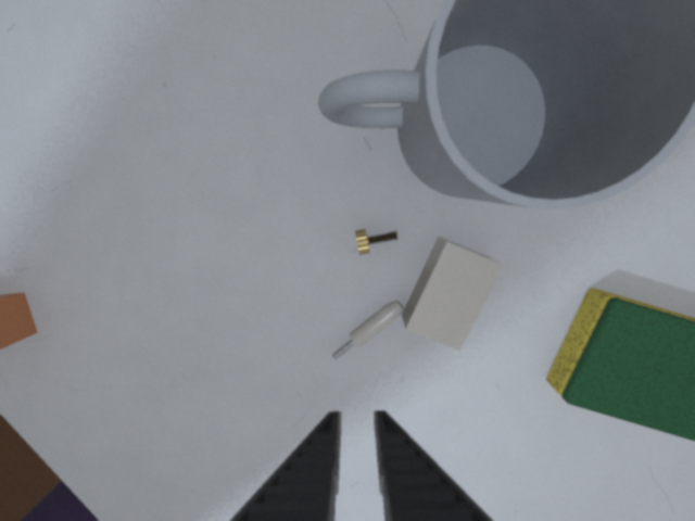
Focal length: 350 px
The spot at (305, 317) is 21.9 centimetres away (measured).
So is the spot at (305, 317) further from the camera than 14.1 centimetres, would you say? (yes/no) yes
